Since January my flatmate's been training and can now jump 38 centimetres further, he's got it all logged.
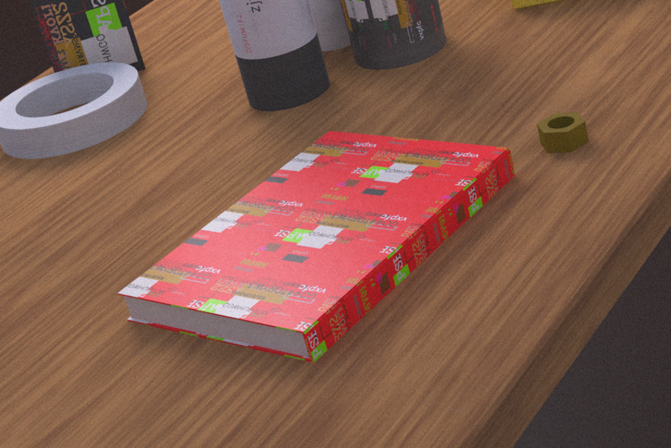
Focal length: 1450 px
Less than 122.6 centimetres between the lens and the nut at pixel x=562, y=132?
yes
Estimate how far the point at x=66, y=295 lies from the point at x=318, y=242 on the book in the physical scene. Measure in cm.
16.1 centimetres
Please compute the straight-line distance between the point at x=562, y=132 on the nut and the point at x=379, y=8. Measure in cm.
21.9 centimetres
